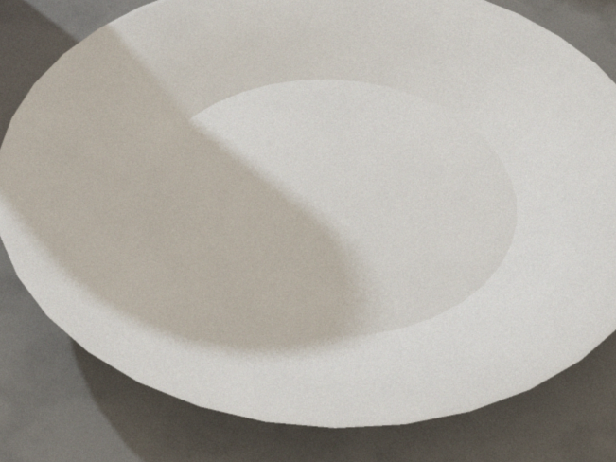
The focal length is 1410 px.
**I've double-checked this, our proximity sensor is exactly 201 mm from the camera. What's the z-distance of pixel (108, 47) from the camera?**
Around 529 mm

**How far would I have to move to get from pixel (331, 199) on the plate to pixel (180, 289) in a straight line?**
Around 67 mm

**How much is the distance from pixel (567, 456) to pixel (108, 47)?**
Around 231 mm

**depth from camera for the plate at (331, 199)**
Around 493 mm

